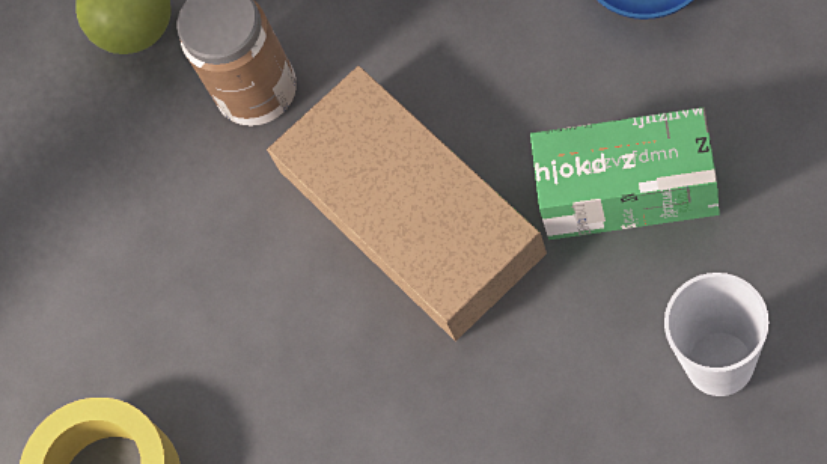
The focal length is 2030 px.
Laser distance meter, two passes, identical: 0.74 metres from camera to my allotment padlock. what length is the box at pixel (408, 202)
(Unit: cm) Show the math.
Distance from the camera ≈ 156.7 cm
Edge pixels: (312, 107), (504, 292)
Size in the image = √((504 - 312)² + (292 - 107)²) = 267 px
Real size = distance from the camera × size in the image / focal length = 156.7 × 267 / 2030 = 20.6 cm
